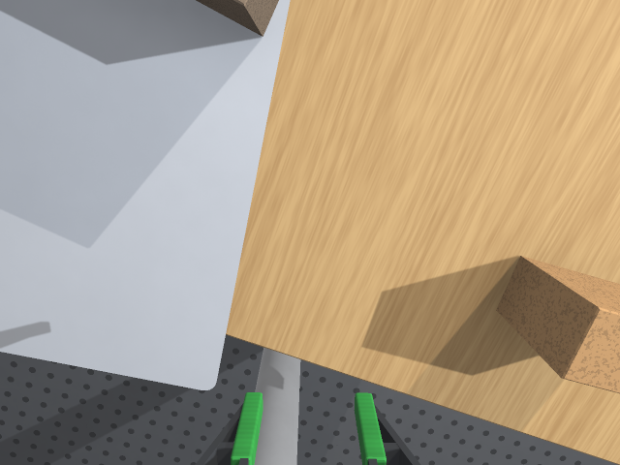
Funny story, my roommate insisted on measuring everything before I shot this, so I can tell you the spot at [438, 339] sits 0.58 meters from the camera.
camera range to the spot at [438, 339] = 0.58 meters
